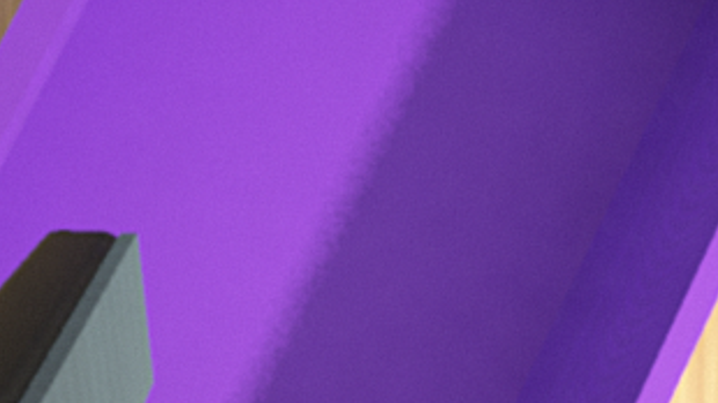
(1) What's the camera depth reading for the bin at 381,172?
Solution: 25.9cm
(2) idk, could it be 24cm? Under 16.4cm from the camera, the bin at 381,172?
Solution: no
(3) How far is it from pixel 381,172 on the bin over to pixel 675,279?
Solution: 7cm
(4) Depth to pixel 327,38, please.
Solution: 25.4cm
